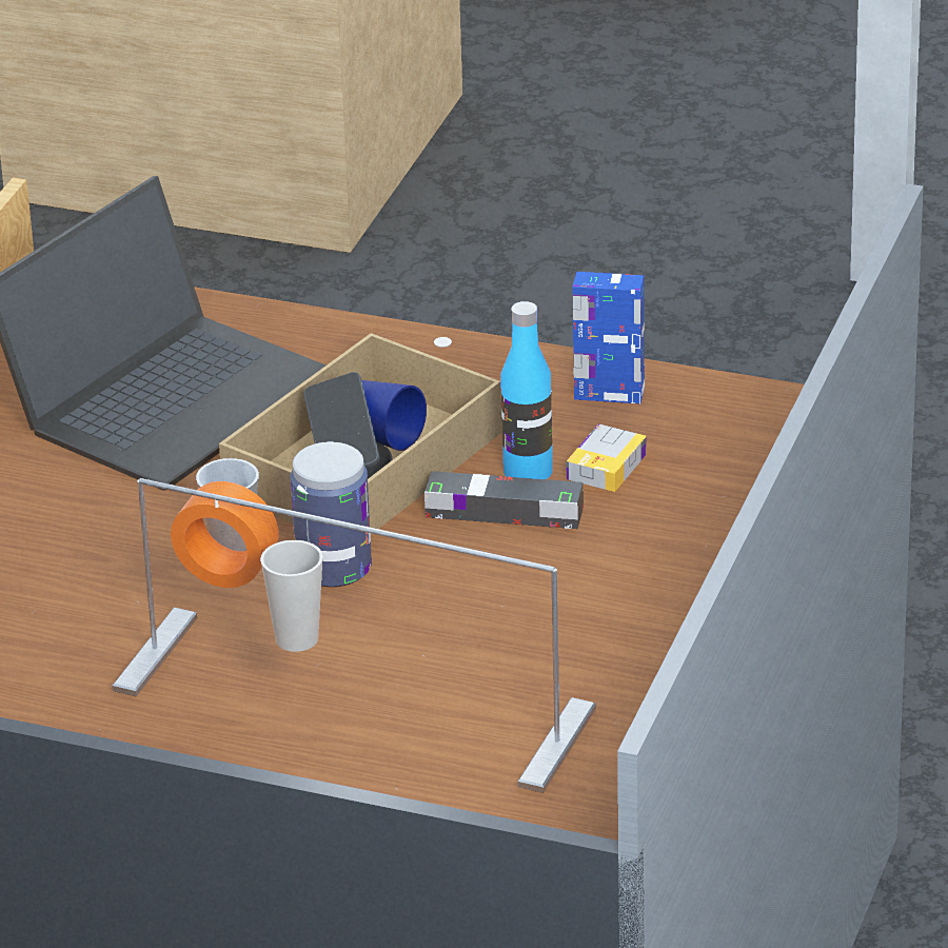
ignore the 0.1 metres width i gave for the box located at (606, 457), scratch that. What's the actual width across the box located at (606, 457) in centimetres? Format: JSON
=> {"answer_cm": 7}
